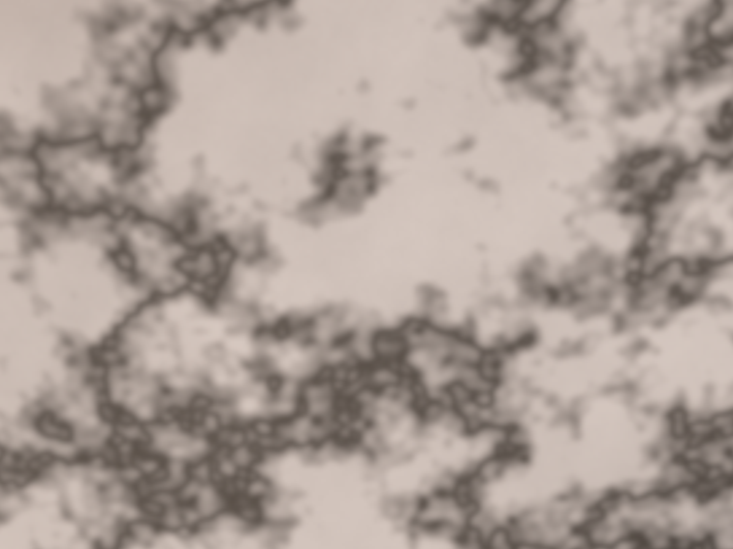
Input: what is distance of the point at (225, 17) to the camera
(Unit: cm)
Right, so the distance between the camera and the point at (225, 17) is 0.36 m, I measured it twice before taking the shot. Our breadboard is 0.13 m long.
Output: 36 cm
